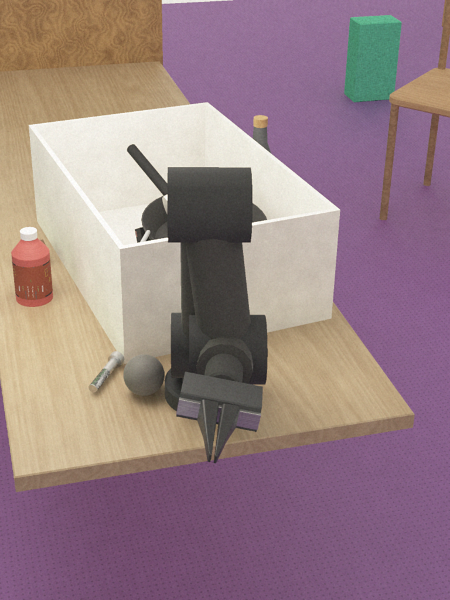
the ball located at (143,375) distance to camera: 1.6m.
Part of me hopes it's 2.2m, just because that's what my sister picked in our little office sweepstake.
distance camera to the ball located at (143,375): 1.6m.
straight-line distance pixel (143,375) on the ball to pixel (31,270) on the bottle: 0.4m.
